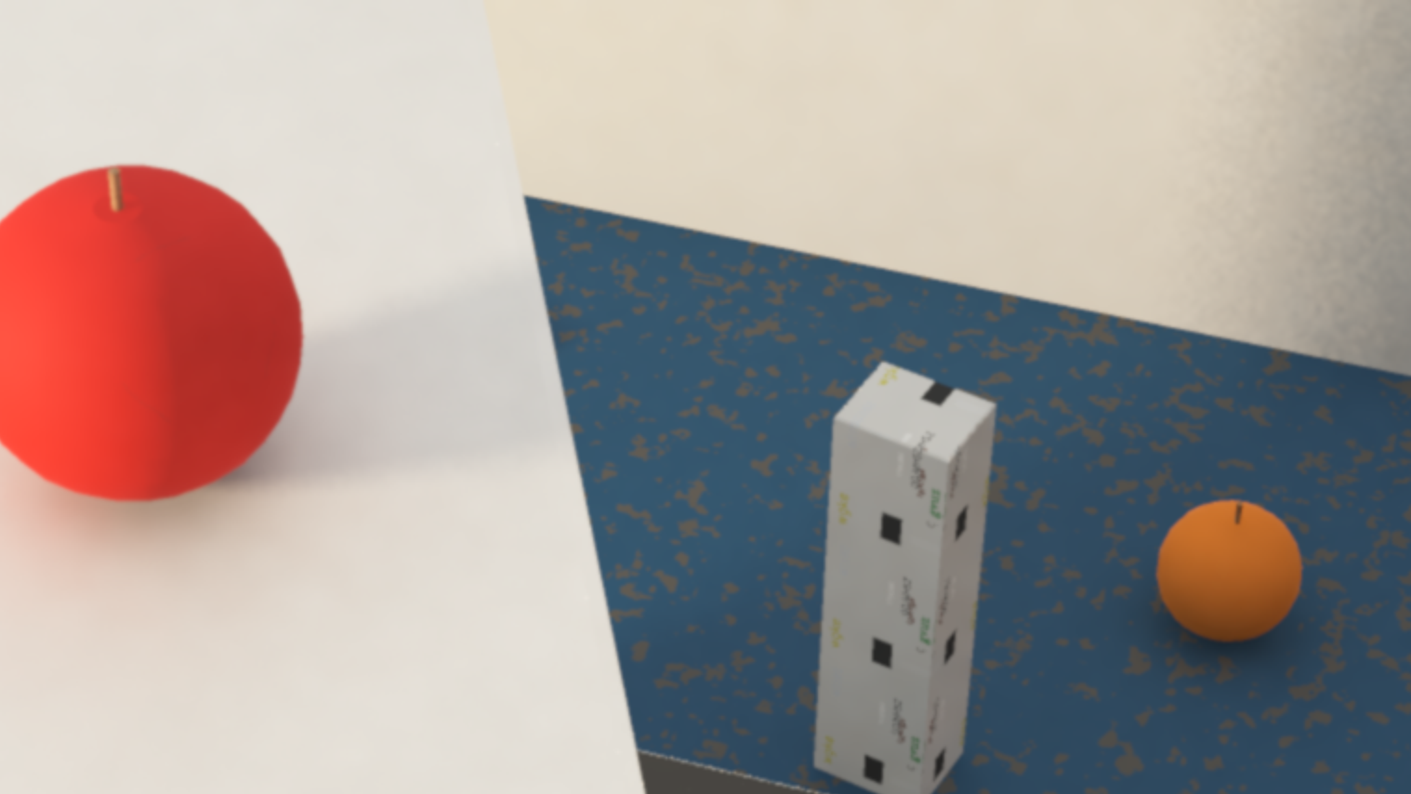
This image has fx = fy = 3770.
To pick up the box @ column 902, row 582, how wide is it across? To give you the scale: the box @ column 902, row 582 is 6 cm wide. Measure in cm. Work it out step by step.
True size = 6.0 cm (from the question)
There's nothing to calculate: the width is 6.0 cm.
